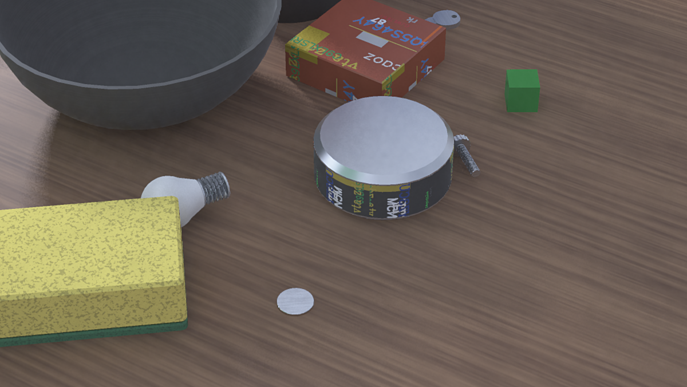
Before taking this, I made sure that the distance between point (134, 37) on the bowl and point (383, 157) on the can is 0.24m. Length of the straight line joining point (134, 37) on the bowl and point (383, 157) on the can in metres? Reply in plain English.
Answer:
I'll go with the given 0.24m.
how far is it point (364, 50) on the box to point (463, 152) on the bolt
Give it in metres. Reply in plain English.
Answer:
I get 0.107m.
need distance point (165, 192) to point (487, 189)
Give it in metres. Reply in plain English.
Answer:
I get 0.2m.
